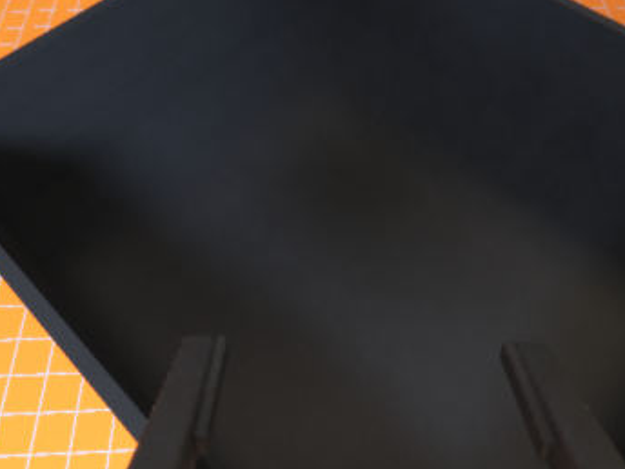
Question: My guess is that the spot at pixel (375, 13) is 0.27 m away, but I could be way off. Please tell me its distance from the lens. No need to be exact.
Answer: 0.32 m

